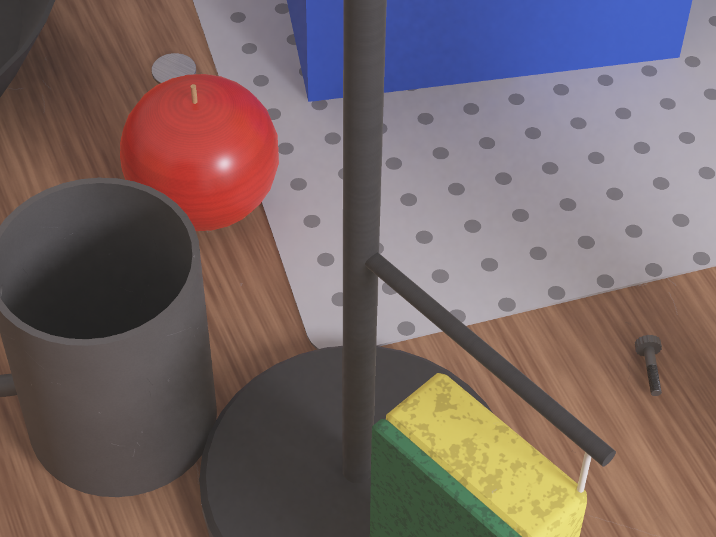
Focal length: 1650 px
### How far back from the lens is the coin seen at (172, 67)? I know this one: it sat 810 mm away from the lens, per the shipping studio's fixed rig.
810 mm

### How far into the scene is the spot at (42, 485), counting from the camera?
about 667 mm

